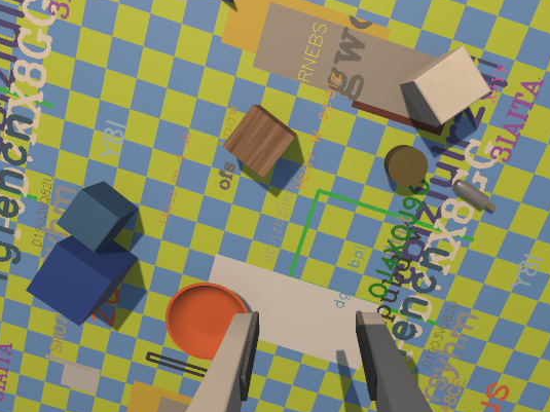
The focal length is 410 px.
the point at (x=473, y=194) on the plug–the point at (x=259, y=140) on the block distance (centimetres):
18.9
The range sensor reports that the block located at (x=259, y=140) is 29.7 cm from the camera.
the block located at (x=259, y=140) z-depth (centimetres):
29.7
